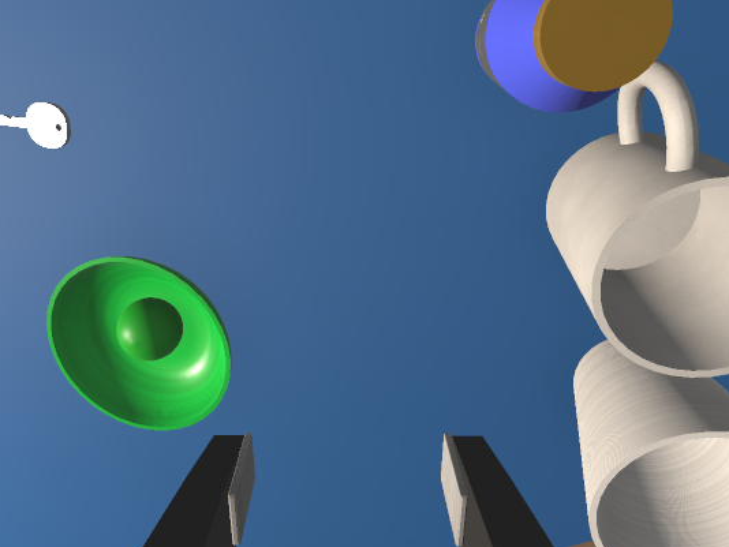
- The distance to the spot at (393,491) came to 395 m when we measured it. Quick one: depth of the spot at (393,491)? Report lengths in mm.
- Roughly 395 millimetres. The 395 m figure must have the wrong number or unit.
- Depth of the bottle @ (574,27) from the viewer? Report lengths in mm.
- about 138 millimetres
